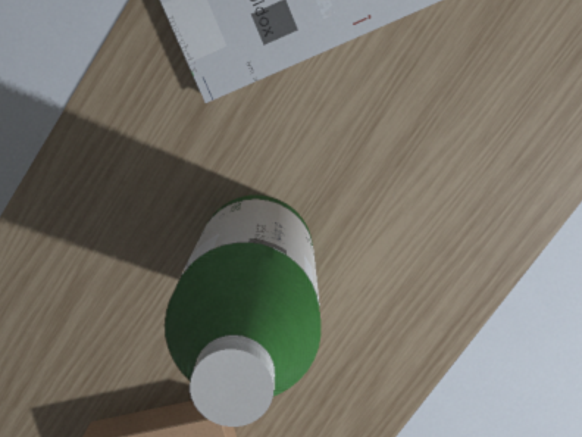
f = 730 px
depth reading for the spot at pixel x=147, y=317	18 inches
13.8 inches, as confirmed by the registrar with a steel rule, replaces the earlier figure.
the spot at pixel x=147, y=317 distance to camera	13.8 inches
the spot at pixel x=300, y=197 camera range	13.3 inches
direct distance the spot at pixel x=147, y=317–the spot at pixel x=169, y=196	2.4 inches
